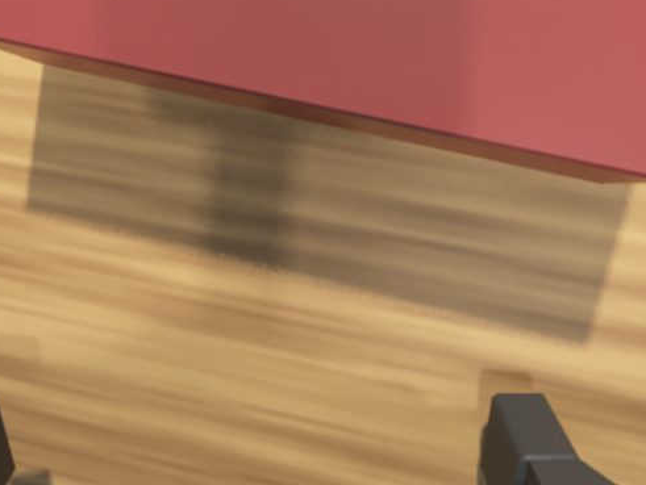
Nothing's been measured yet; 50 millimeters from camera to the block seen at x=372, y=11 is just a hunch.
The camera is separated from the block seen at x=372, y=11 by 83 millimeters.
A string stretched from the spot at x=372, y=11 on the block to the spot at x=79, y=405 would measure 96 millimeters.
